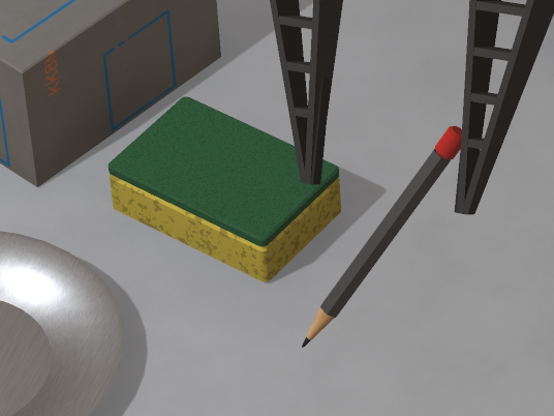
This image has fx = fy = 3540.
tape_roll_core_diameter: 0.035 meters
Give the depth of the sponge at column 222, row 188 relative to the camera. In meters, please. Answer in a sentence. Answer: Along the camera's viewing axis, the sponge at column 222, row 188 is 1.66 meters out.
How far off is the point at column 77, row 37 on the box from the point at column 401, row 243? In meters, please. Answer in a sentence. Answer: The Euclidean distance from the point at column 77, row 37 on the box to the point at column 401, row 243 measures 0.18 meters.
